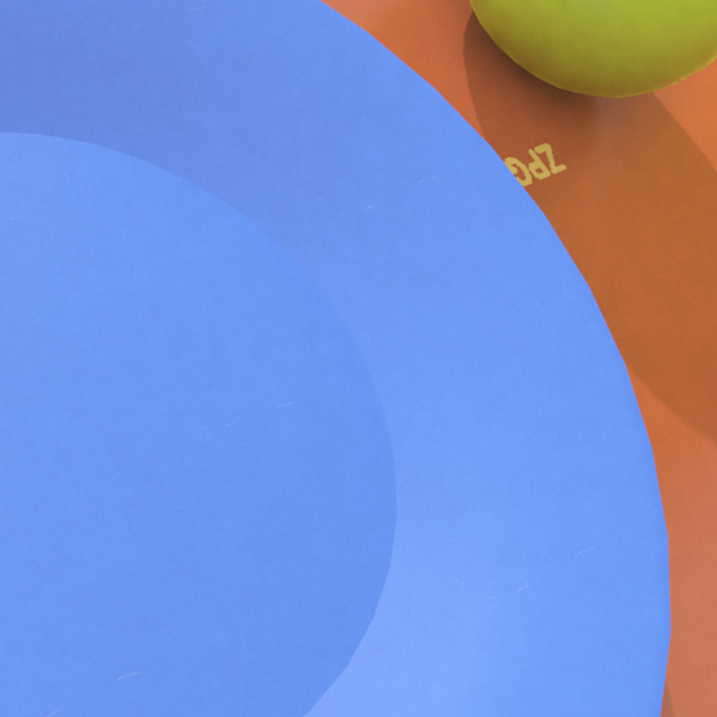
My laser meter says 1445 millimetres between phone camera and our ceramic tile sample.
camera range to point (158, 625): 167 millimetres
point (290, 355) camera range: 201 millimetres
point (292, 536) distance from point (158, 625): 27 millimetres
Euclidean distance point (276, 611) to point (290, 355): 46 millimetres
